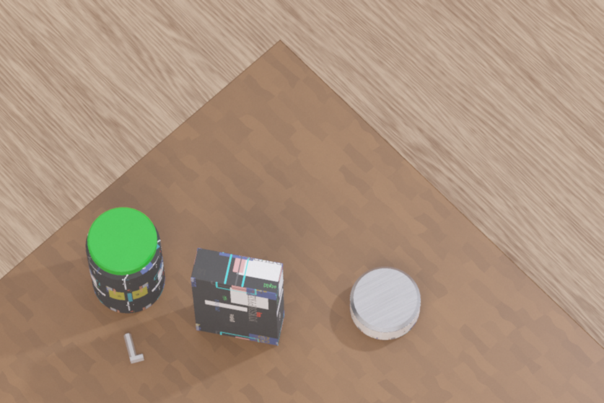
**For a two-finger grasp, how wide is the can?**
~8 cm

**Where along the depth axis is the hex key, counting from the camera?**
~359 cm

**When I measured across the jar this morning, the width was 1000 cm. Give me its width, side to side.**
About 9 cm, going by the photo. Is 1000 cm a typo?

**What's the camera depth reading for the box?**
~346 cm

